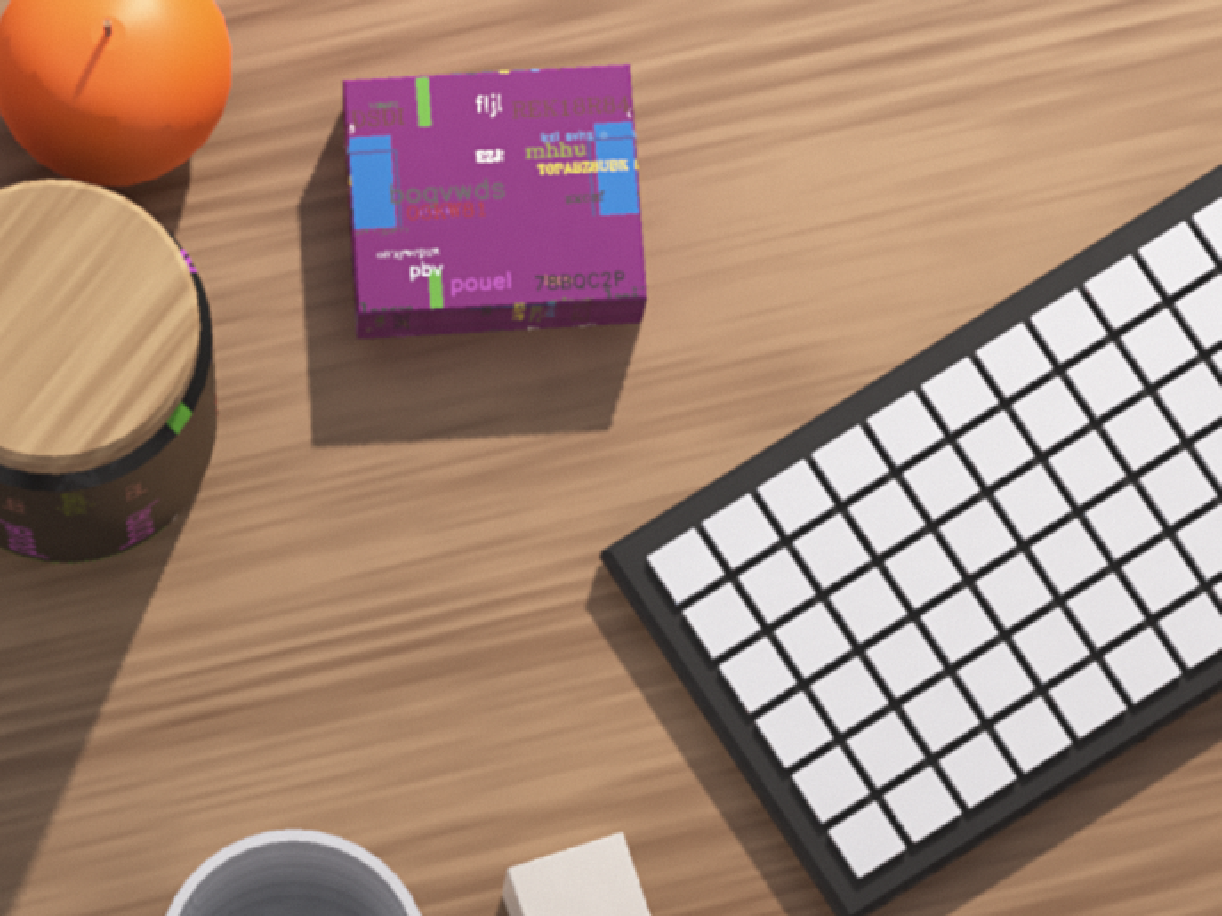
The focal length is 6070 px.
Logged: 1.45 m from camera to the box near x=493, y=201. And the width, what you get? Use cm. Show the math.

Distance ≈ 145.0 cm, as given
Edge pixels: (350, 210), (639, 193)
Apparent span = √((639 − 350)² + (210 − 193)²) = 289 px
Actual span = distance × apparent span ÷ focal length = 145.0 × 289 ÷ 6070 = 6.9 cm
